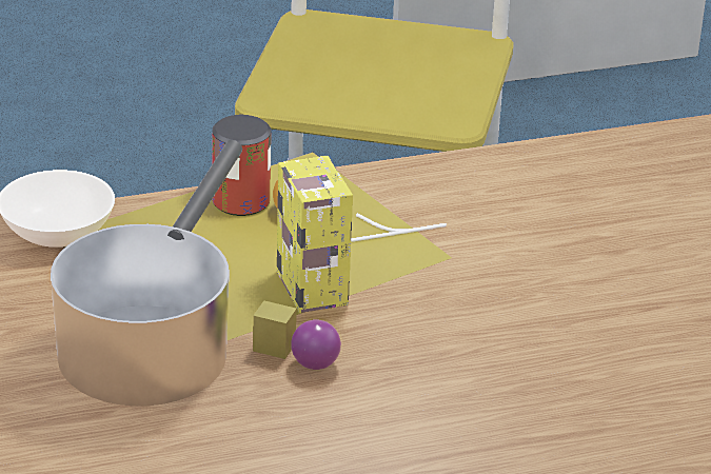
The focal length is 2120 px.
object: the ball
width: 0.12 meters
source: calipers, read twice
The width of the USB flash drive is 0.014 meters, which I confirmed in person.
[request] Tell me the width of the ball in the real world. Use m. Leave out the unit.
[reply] 0.12
